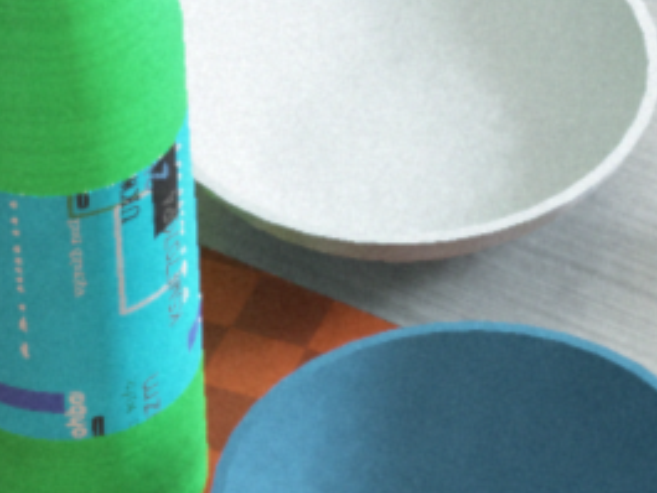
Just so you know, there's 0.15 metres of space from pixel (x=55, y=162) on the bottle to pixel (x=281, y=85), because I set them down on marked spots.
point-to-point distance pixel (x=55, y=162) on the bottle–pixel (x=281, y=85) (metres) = 0.15
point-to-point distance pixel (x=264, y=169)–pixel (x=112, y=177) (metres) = 0.13
